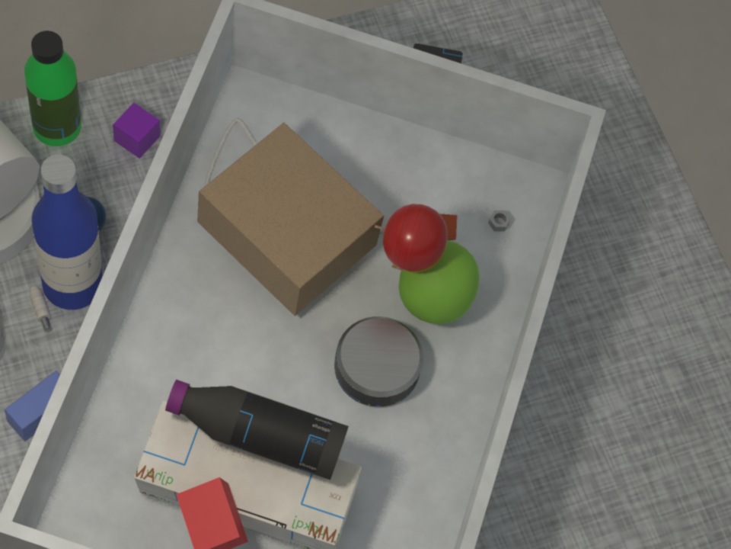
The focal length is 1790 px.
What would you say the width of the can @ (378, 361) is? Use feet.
0.3 feet.
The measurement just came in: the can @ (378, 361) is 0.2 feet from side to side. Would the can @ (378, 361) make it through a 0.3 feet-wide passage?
Yes.
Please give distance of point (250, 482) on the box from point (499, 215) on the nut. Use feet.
1 foot.
